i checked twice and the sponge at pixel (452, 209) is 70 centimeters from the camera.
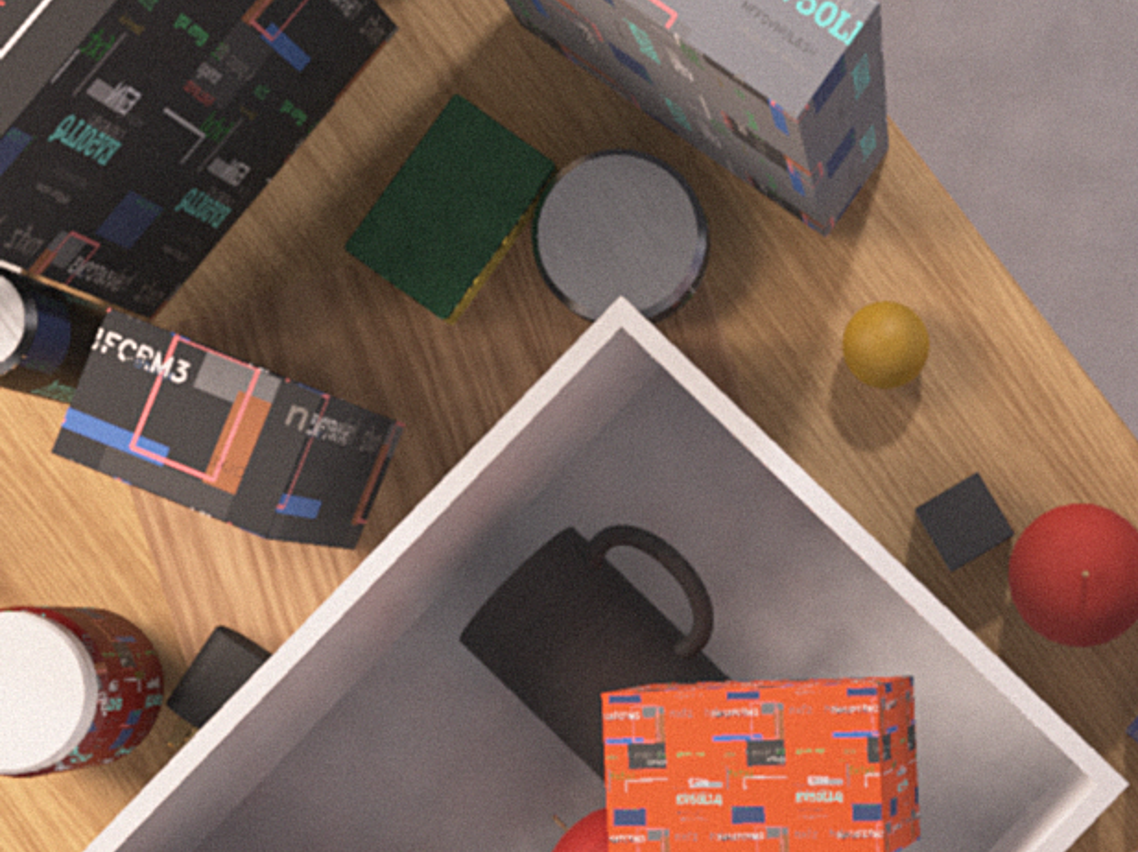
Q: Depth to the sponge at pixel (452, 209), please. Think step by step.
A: Depth ≈ 70.0 cm (your figure)
No estimate is needed, so the answer is 70.0 cm.
